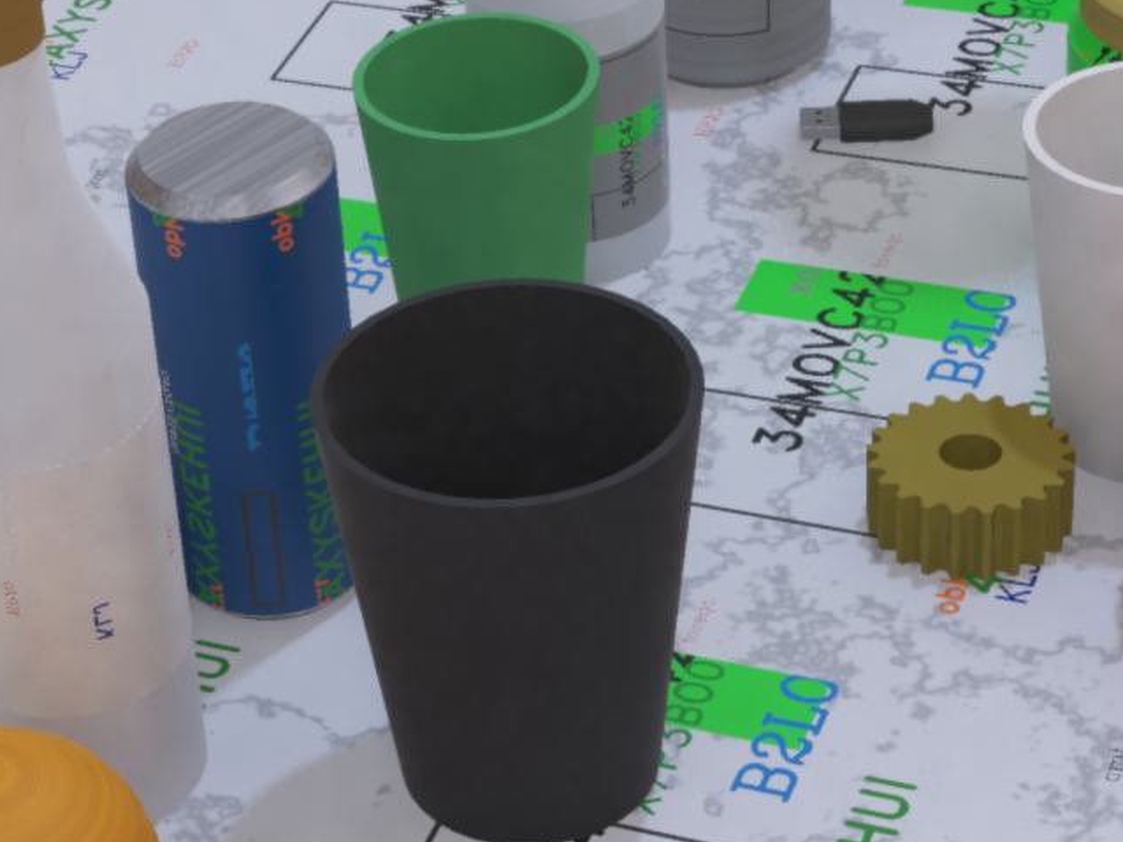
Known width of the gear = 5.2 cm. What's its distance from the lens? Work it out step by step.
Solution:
True size ≈ 5.2 cm (given)
Edge pixels: (867, 486), (1072, 486)
Size in the image = 1072 - 867 = 205 px
Focal length ≈ 3780 px
Distance from the camera = focal length · true size / size in the image = 3780 · 5.2 / 205 = 95.9 cm
